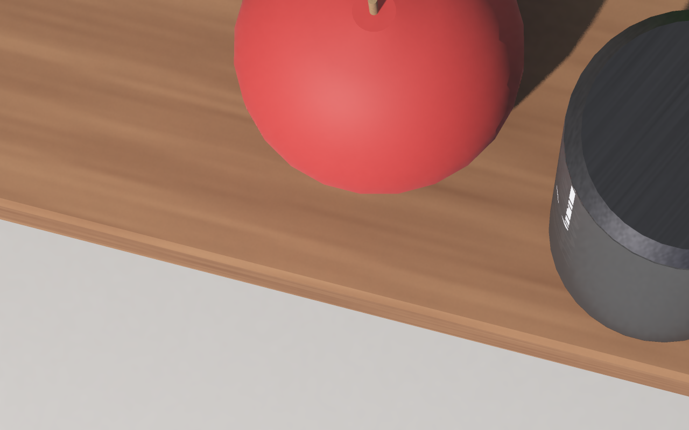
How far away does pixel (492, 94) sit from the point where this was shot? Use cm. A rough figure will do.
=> 65
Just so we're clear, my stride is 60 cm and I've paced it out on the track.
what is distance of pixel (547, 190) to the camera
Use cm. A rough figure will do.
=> 70
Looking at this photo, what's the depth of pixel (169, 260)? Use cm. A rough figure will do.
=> 73
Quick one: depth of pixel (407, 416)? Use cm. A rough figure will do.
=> 150
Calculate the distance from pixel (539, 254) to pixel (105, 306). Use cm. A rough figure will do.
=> 85
